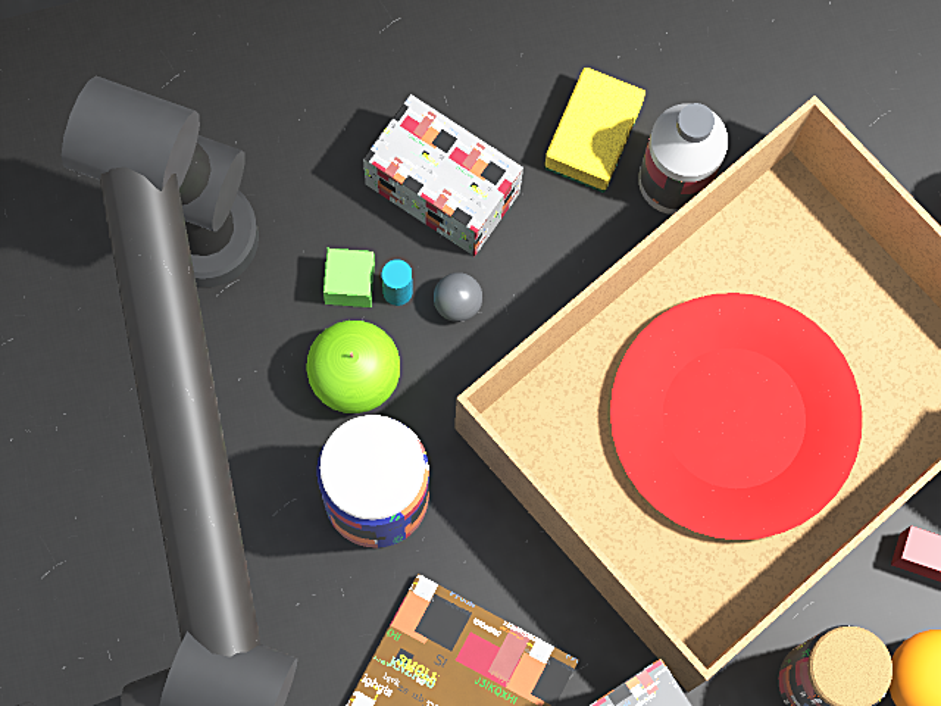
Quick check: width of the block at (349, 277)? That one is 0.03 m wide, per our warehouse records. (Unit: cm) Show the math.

Physical span = 3.0 cm, as given
There's nothing to calculate: the width is 3.0 cm.
